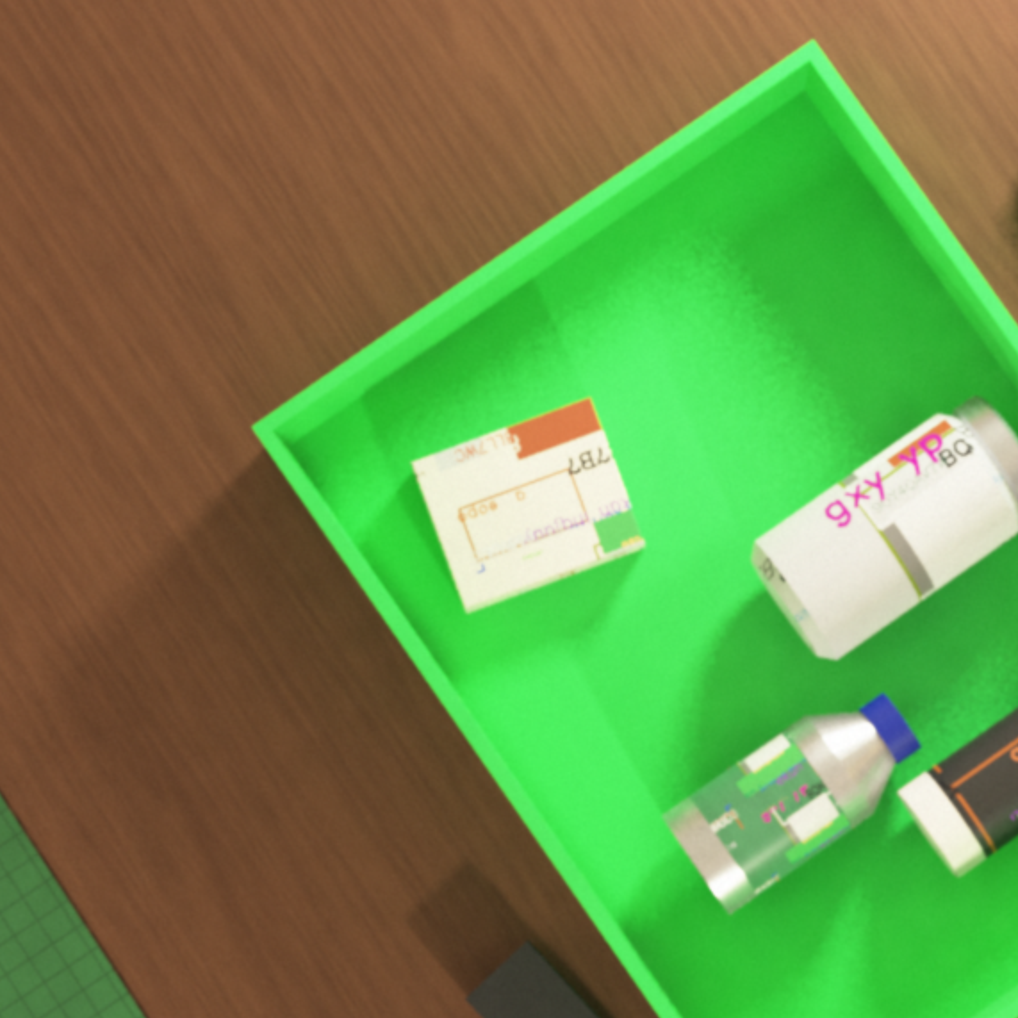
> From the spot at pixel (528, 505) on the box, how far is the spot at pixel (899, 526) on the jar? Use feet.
0.6 ft
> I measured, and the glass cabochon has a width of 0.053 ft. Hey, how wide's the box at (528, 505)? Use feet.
0.3 ft
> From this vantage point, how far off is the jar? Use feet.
6.1 ft
